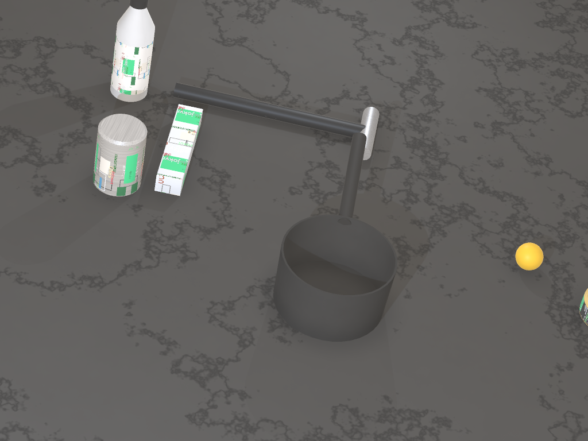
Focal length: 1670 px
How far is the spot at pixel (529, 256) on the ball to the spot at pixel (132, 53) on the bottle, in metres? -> About 0.7 meters
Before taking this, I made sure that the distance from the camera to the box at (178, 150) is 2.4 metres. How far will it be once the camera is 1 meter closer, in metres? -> 1.4 meters
